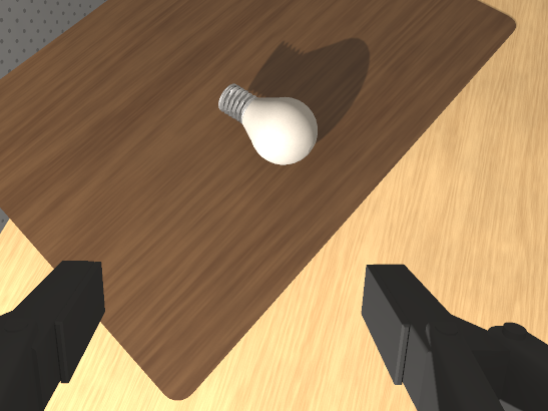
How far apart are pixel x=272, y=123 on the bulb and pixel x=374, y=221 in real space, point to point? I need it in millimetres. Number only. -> 110
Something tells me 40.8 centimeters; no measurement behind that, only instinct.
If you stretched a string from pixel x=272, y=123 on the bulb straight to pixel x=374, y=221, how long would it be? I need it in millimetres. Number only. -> 110
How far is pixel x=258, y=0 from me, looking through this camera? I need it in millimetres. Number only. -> 448
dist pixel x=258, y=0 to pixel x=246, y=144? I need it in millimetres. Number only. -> 170
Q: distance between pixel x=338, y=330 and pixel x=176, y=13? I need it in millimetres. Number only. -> 339
